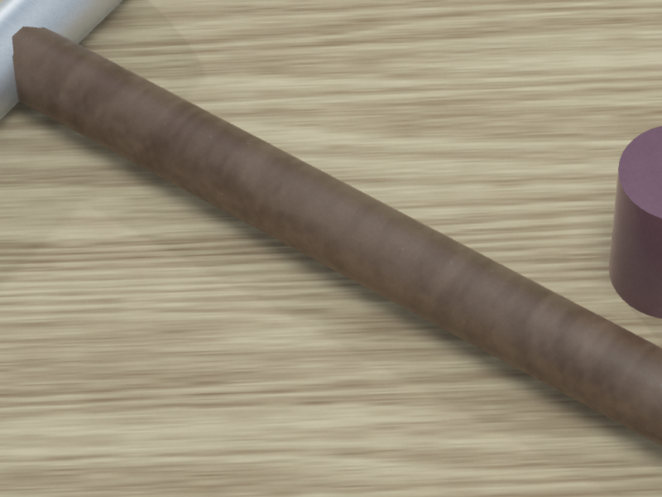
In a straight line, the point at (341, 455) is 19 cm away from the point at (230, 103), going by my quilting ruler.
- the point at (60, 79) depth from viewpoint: 110.5 cm.
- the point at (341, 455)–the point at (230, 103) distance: 19 cm.
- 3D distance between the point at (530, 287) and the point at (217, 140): 14.6 cm.
